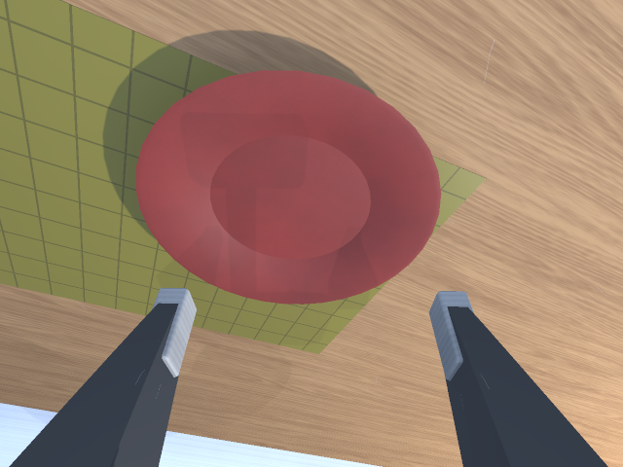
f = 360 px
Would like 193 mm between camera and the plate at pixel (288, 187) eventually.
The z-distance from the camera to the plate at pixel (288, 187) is 211 mm.
